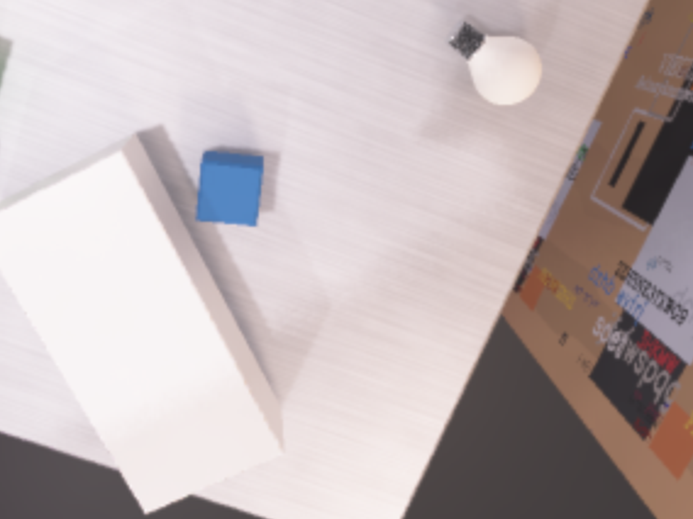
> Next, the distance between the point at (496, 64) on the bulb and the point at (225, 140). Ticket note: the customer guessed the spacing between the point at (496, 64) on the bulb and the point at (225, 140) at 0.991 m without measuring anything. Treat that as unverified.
0.115 m
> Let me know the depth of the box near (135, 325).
0.373 m
